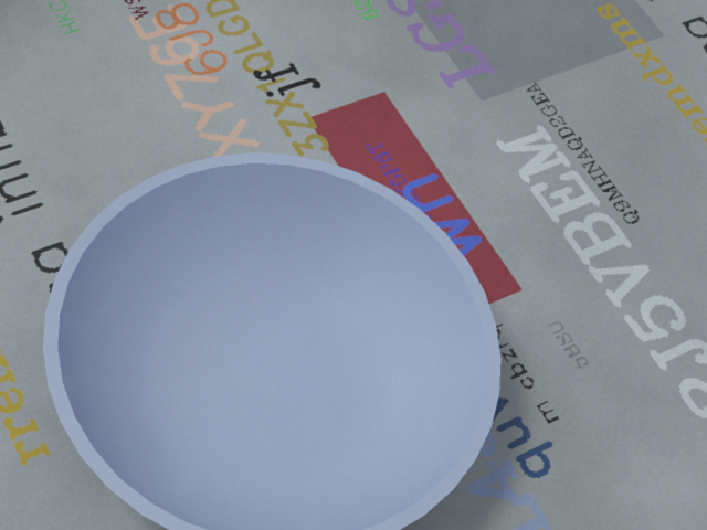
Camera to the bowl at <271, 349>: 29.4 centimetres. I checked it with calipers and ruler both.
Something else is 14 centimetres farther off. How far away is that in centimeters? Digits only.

43.4

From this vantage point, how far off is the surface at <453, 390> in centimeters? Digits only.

28.2

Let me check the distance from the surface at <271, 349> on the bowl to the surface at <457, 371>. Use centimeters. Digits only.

4.4

